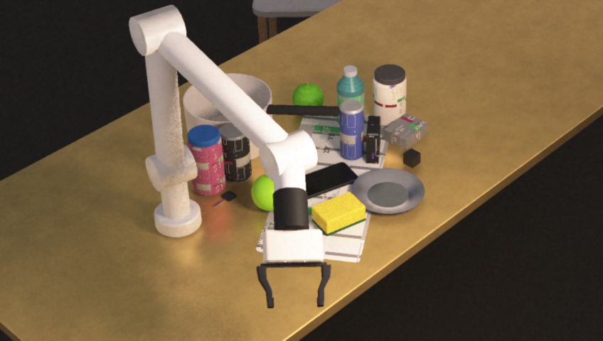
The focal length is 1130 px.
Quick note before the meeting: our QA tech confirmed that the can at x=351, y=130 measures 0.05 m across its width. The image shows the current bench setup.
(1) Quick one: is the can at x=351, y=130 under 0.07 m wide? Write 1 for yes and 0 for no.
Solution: 1
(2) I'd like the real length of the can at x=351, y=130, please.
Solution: 0.14 m.
